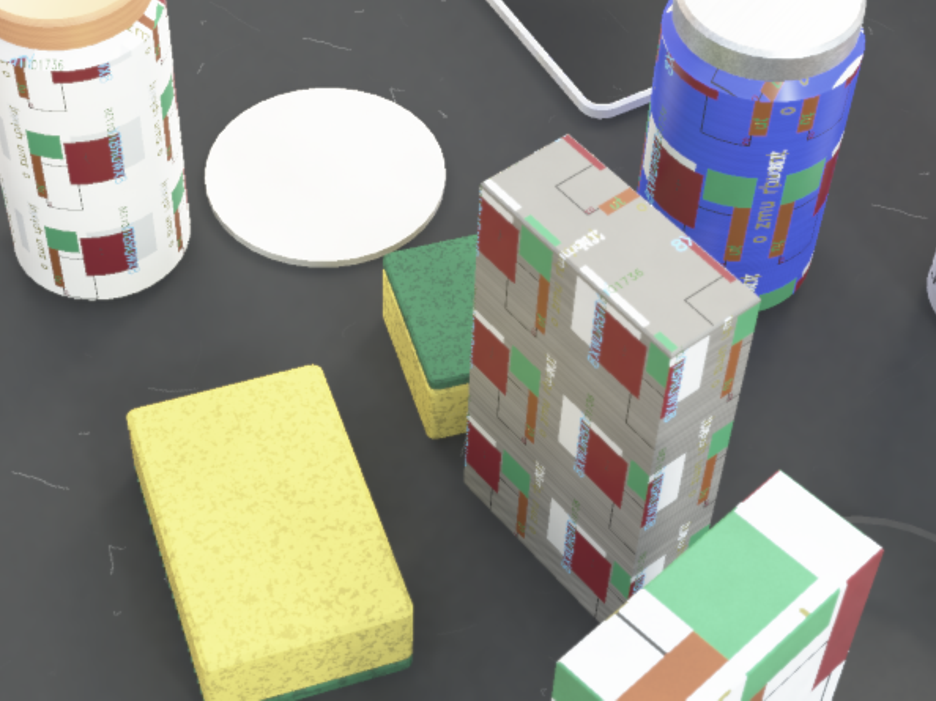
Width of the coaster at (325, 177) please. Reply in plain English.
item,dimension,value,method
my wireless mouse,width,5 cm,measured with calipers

The coaster at (325, 177) measures 10.2 cm across.

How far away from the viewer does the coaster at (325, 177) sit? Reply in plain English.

Along the camera's viewing axis, the coaster at (325, 177) is 84.7 cm out.

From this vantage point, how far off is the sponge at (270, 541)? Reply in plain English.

Relative to the camera, the sponge at (270, 541) sits at a depth of 68.8 cm.

